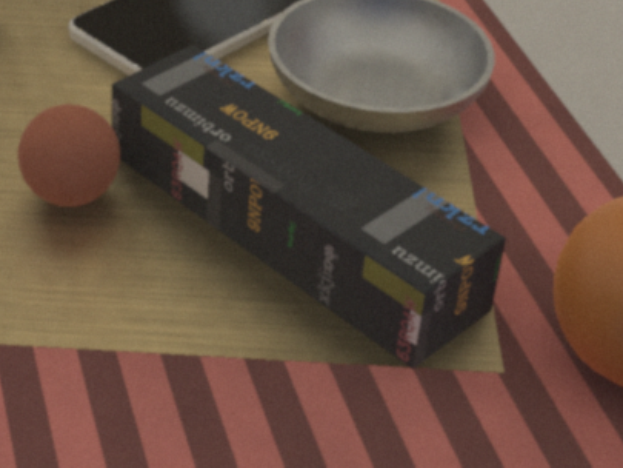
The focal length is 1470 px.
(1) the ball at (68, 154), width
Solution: 4.1 centimeters.
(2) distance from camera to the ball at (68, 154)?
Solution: 59.5 centimeters.
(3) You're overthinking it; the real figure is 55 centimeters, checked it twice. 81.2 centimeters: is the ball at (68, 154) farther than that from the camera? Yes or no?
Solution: No.
